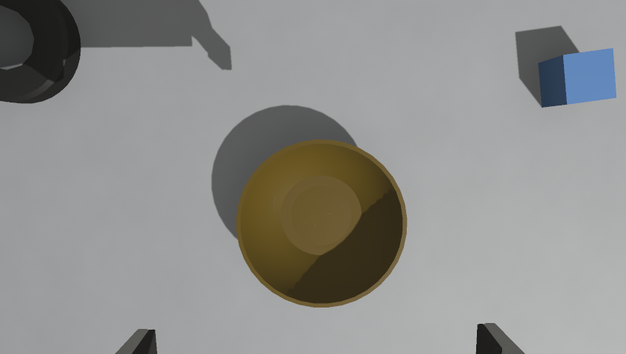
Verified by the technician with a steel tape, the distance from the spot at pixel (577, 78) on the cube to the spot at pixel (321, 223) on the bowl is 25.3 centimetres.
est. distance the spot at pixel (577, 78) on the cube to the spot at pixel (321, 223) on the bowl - 25.3 centimetres
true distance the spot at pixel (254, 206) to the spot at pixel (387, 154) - 13.4 centimetres
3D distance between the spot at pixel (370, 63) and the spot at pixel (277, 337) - 28 centimetres
